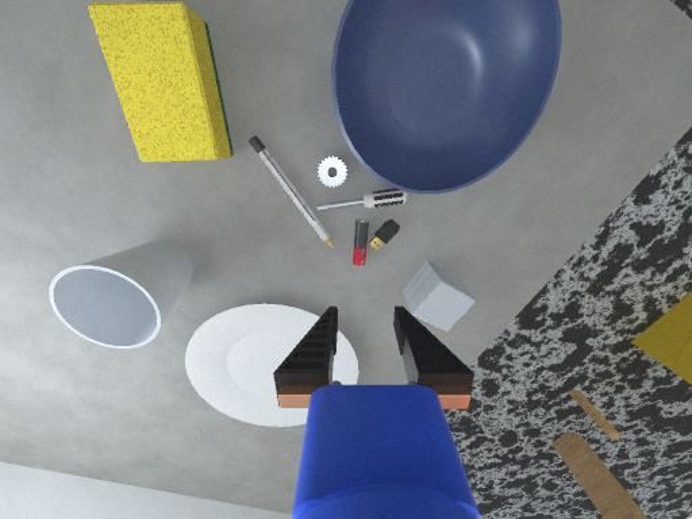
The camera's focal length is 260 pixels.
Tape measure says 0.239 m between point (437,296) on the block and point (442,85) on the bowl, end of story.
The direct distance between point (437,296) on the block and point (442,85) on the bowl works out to 0.239 m.
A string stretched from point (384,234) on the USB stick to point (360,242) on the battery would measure 0.034 m.
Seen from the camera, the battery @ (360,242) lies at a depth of 0.341 m.
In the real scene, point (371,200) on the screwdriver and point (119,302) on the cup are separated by 0.339 m, point to point.
